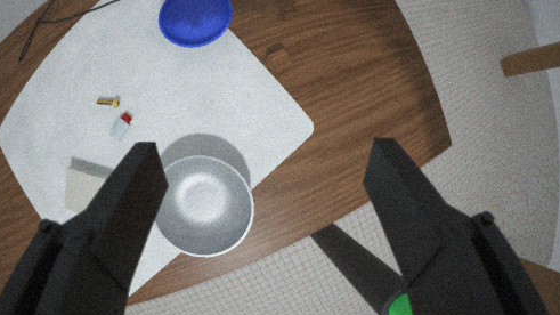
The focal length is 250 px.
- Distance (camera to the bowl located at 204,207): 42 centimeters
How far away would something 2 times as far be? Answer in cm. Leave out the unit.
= 84
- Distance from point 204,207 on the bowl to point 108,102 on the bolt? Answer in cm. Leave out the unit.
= 26.4
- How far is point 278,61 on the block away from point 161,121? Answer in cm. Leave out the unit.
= 23.3
